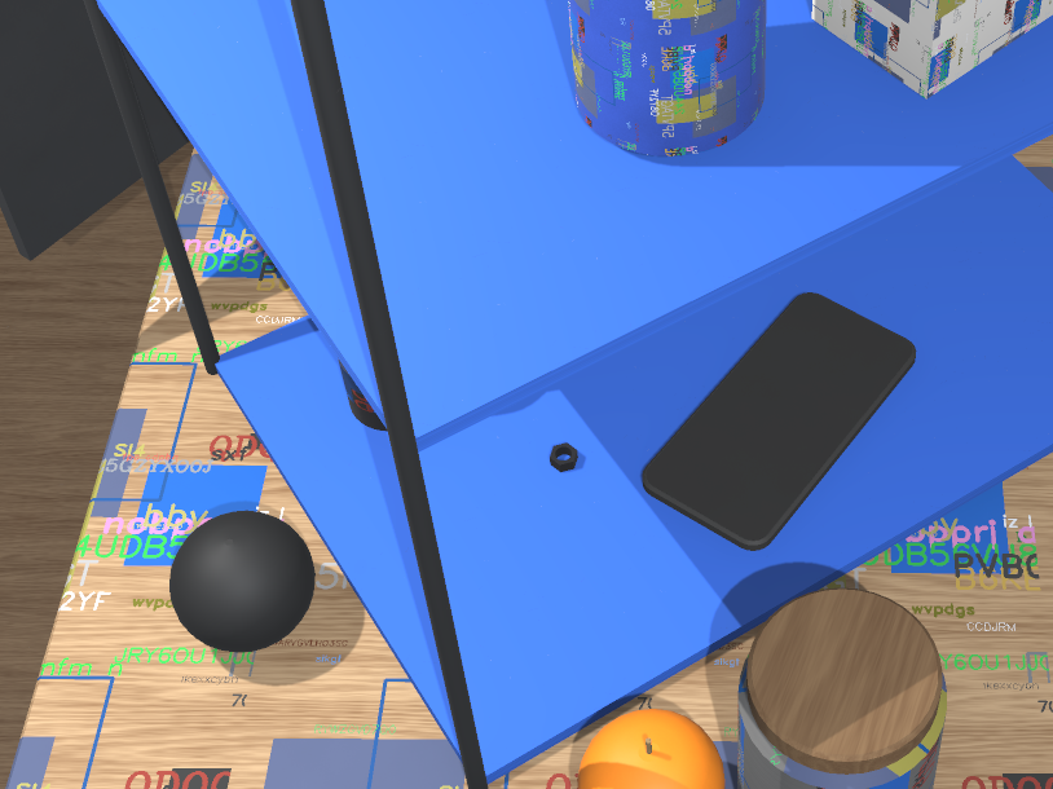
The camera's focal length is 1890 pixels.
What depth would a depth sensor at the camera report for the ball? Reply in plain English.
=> The distance from the camera to the ball is 87cm.
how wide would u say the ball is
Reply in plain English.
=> Width-wise, the ball comes in at 6.5cm.
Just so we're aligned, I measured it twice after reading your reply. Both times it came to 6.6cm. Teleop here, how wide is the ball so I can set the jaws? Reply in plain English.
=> The true width of the ball is 6.6cm.
